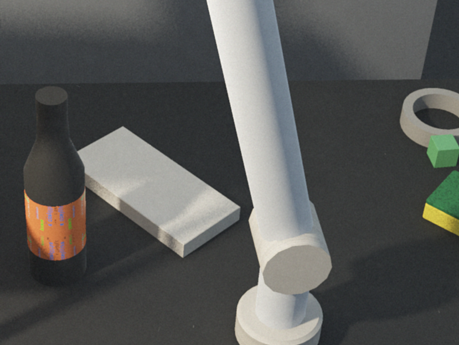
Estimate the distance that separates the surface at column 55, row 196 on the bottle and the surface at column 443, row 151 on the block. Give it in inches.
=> Straight line: 20.1 in.
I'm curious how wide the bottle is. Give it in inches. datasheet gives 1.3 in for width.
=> 1.3 in wide.
